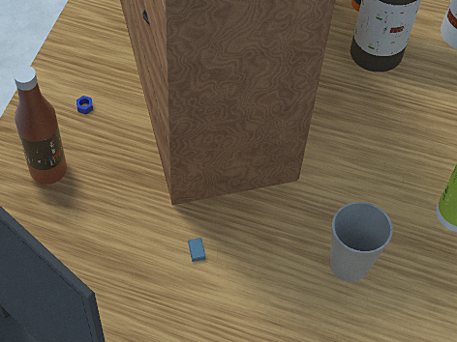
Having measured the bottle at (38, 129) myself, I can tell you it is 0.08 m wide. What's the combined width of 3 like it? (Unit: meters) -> 0.24 m
